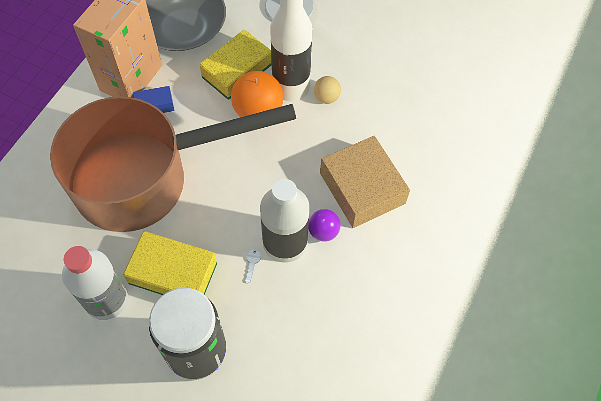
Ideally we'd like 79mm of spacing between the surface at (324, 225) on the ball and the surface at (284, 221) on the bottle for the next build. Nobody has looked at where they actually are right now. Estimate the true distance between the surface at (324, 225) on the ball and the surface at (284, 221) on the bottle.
99mm.
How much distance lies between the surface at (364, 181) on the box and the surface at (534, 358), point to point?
328mm.
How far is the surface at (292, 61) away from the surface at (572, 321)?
532mm.
